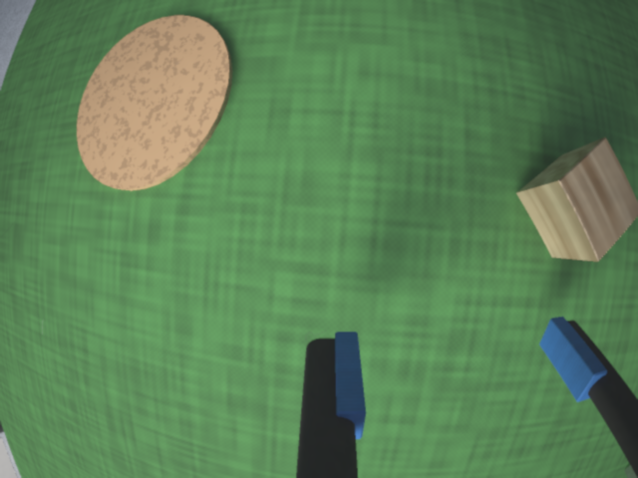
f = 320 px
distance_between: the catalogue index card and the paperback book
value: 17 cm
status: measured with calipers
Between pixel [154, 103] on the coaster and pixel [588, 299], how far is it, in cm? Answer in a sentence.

Measured point to point, pixel [154, 103] on the coaster and pixel [588, 299] are 22 cm apart.

